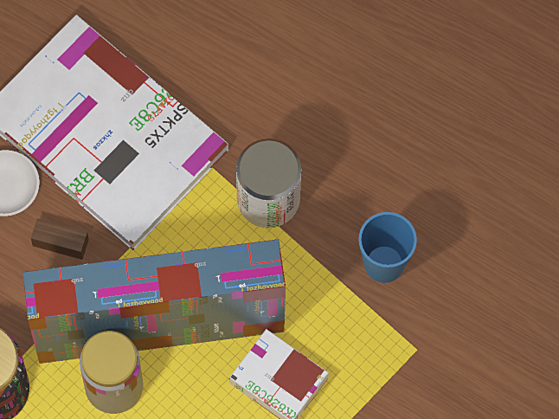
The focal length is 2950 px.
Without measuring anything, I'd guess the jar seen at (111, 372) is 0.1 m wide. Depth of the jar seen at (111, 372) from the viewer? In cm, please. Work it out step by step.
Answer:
Physical size ≈ 6.5 cm
Edges: (82, 377), (140, 367)
Apparent size = √((140 − 82)² + (377 − 367)²) = 59 px
Distance = focal length × physical size / apparent size = 2950 × 6.5 / 59 = 325.0 cm
